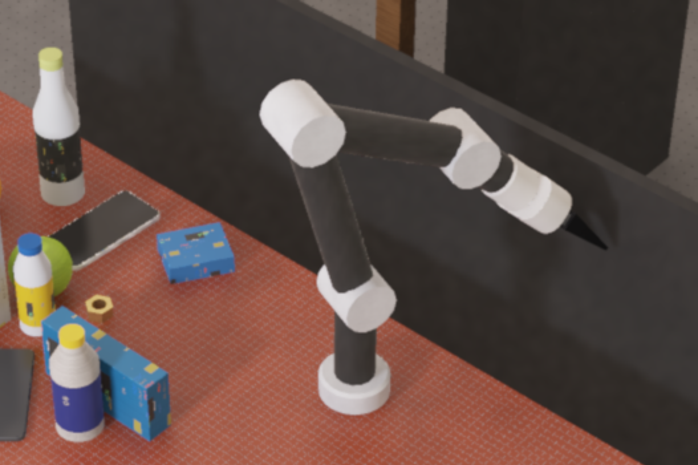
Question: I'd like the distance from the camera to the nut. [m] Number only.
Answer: 2.98

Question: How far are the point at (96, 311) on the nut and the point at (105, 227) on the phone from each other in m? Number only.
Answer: 0.18

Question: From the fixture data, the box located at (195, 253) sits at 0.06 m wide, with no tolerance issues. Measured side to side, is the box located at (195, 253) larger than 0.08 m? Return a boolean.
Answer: false

